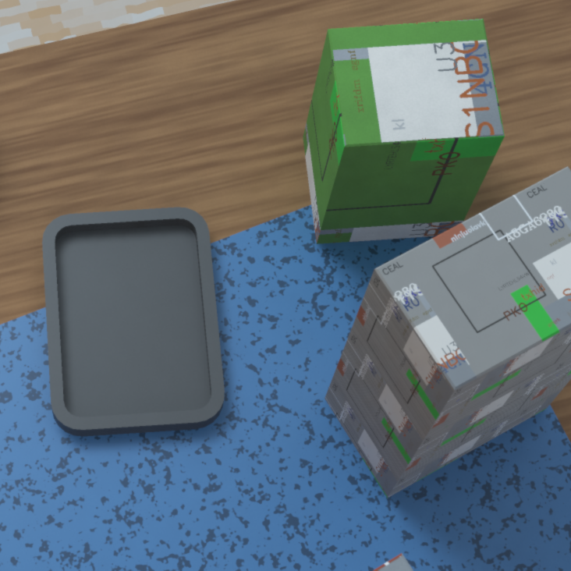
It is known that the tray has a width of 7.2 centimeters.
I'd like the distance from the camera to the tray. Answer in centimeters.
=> 69
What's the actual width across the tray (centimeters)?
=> 7.2
